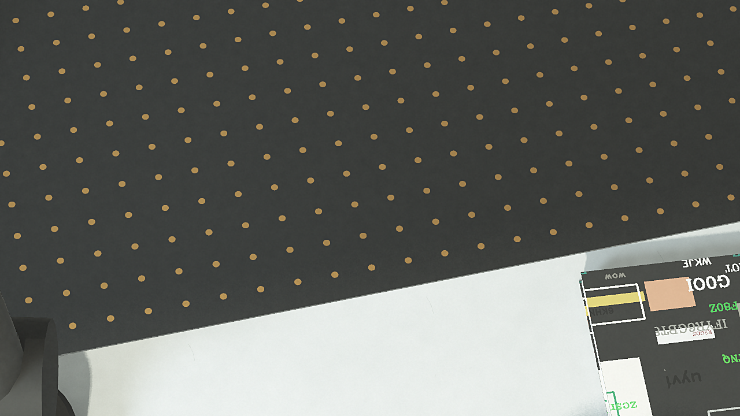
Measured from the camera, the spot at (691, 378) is 1.61 m away.
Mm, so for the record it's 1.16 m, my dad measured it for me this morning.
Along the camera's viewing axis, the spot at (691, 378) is 1.16 m out.
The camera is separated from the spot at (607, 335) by 1.17 m.
